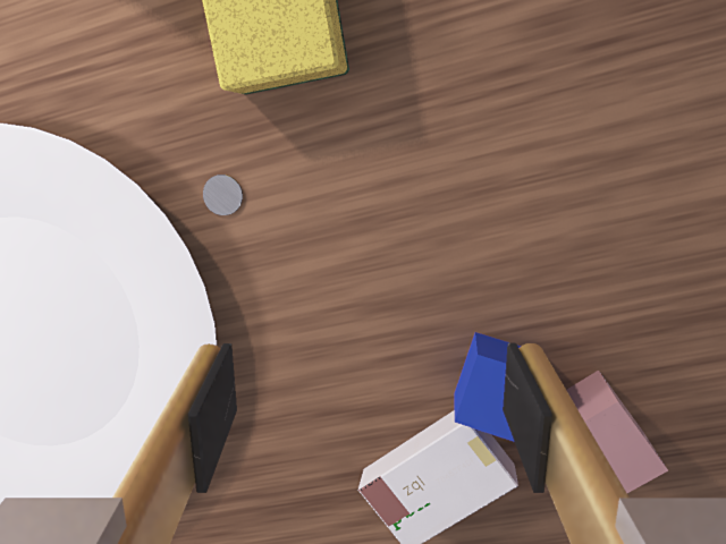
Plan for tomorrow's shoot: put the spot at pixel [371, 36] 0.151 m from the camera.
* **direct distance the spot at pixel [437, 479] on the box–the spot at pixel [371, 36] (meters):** 0.239
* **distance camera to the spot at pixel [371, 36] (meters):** 0.328
